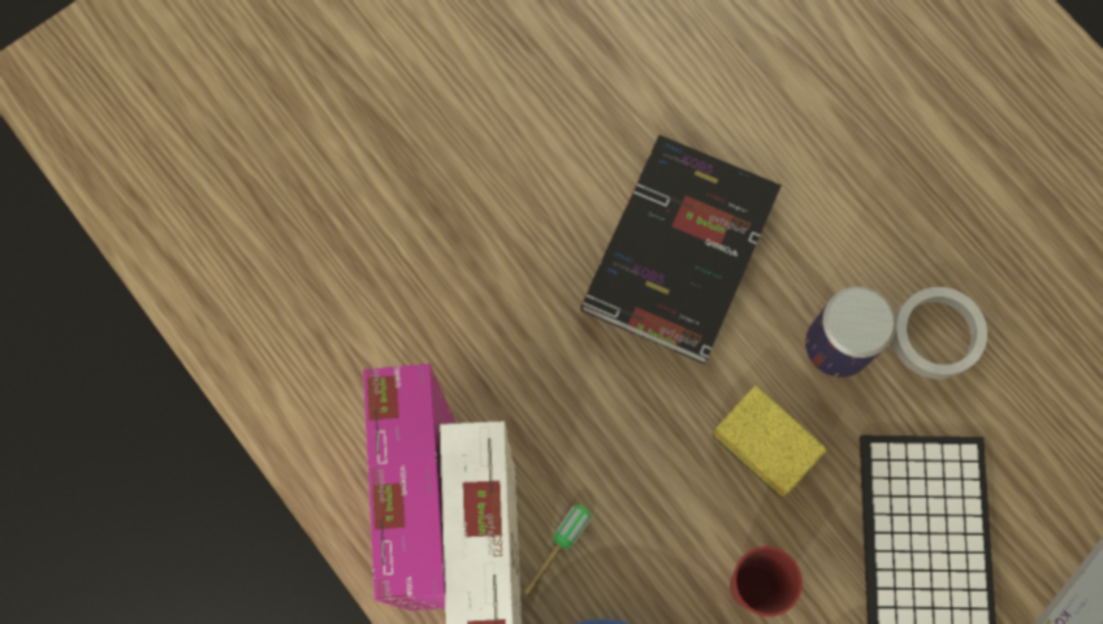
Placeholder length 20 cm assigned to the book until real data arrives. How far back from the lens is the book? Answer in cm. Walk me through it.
True size ≈ 22.0 cm
Edge pixels: (641, 337), (718, 159)
Size in the image = √((718 − 641)² + (337 − 159)²) = 194 px
Focal length ≈ 1330 px
Depth = focal length × true size / size in the image = 1330 × 22.0 / 194 = 150.8 cm
